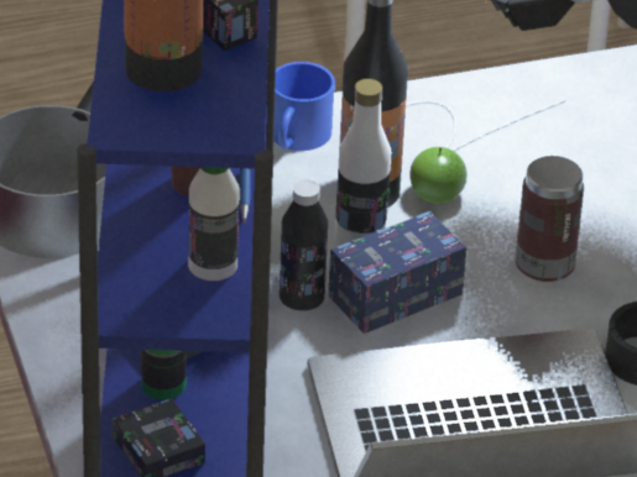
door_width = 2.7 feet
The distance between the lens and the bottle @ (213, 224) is 10 feet.
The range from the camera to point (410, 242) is 11 feet.
